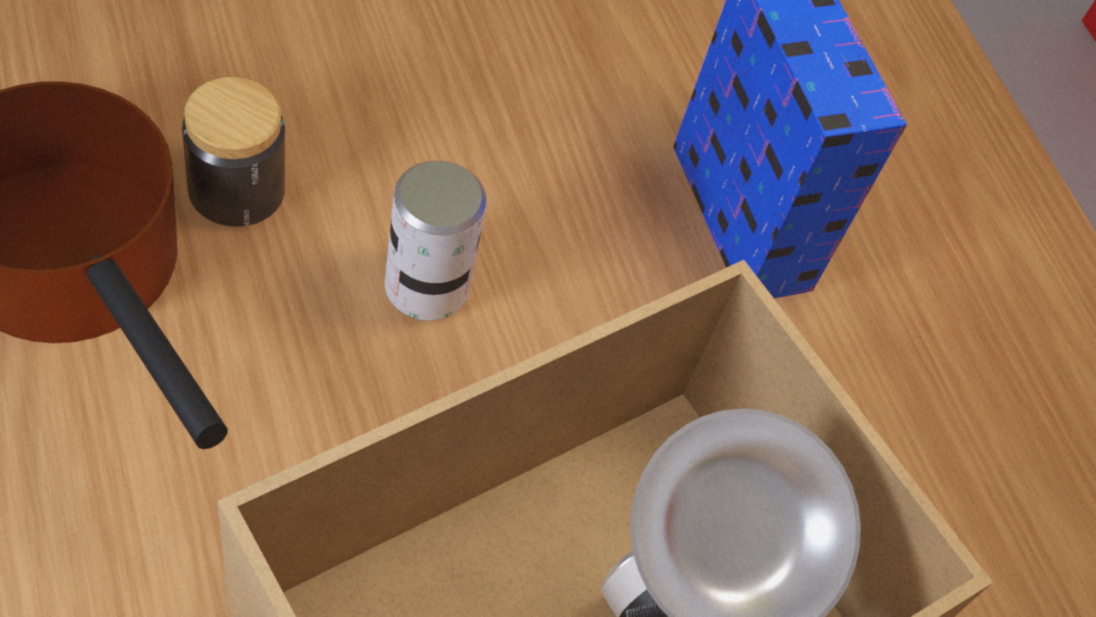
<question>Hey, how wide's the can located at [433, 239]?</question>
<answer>Just about 6.4 cm.</answer>
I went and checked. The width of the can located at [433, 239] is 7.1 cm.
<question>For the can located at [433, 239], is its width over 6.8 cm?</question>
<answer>Yes.</answer>
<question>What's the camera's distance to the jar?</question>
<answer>The camera is 113.4 cm from the jar.</answer>
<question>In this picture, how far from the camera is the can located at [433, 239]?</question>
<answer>Depth: 109.5 cm.</answer>
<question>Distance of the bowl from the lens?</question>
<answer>98.7 cm.</answer>
